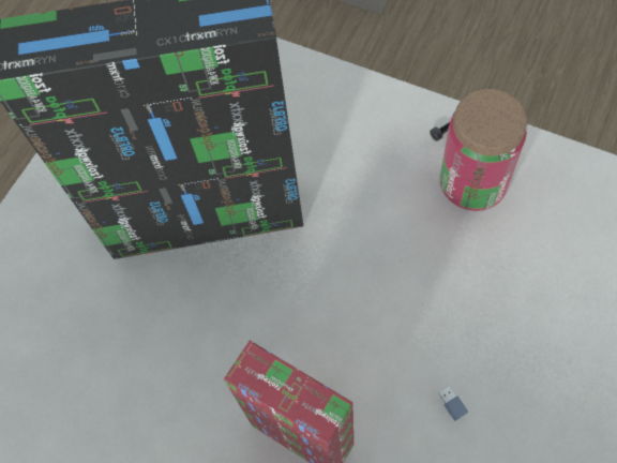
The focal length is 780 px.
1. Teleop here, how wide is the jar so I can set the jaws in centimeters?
~7 centimetres
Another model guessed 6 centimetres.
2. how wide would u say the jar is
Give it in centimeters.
~7 centimetres
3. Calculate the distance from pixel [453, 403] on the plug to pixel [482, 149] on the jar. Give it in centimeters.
~24 centimetres
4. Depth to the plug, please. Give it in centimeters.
~73 centimetres
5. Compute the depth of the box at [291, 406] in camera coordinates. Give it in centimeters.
~57 centimetres
